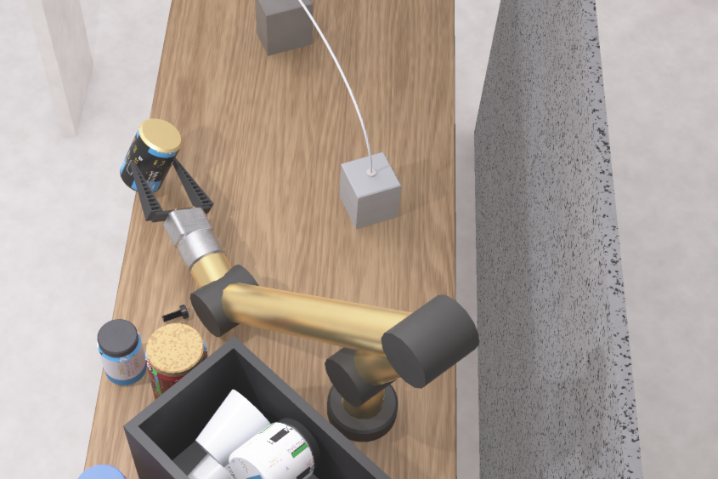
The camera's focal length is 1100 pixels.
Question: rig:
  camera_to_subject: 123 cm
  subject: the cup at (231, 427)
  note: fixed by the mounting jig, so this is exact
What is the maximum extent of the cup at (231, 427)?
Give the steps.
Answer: Depth ≈ 123.0 cm (as stated)
Opposite edges: (206, 451), (252, 405)
Span in the image = √((252 - 206)² + (451 - 405)²) = 65 px
Physical span = depth × span in the image / focal length = 123.0 × 65 / 1100 = 7.3 cm
